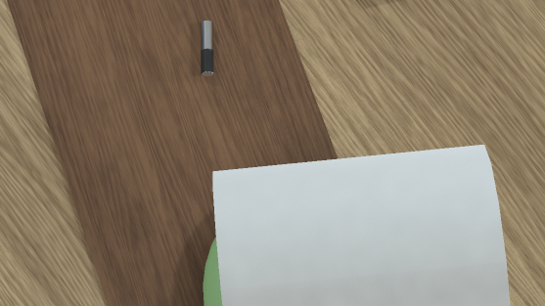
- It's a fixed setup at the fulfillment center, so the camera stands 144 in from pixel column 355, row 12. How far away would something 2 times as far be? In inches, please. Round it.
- 288 in
